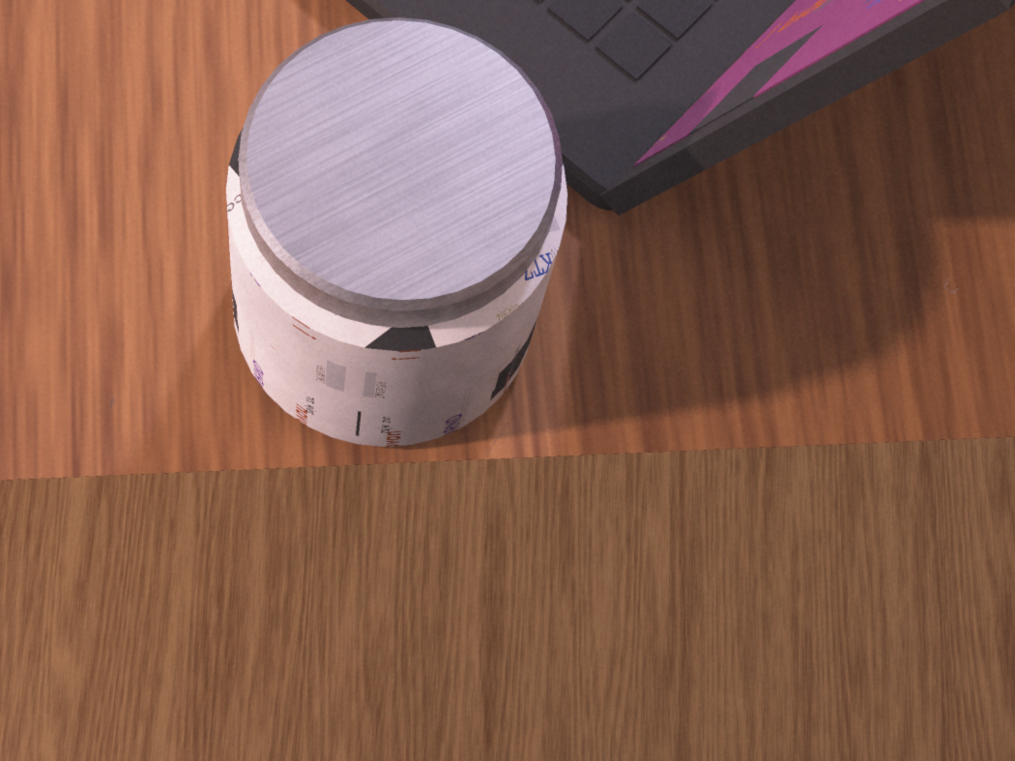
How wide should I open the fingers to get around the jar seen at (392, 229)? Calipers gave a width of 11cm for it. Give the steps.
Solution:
Actual size: about 11.0 cm (given)
There's nothing to calculate: the width is 11.0 cm.
